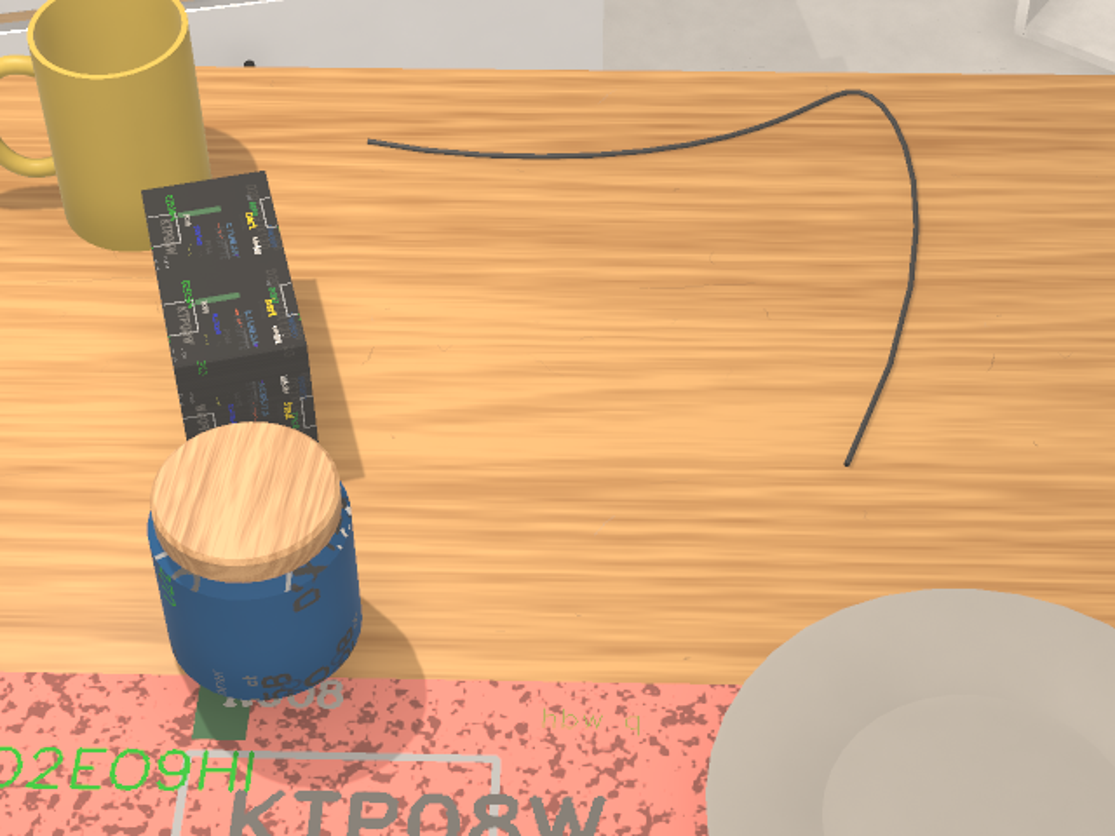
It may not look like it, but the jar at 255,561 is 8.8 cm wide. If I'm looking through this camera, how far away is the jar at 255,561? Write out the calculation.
Physical size = 8.8 cm, as given
Endpoints: (155, 571), (354, 550)
Size in the image = sqrt((354 - 155)^2 + (571 - 550)^2) = 200 px
Focal length ≈ 2330 px
Distance from the camera = focal length * physical size / size in the image = 2330 * 8.8 / 200 = 102.5 cm
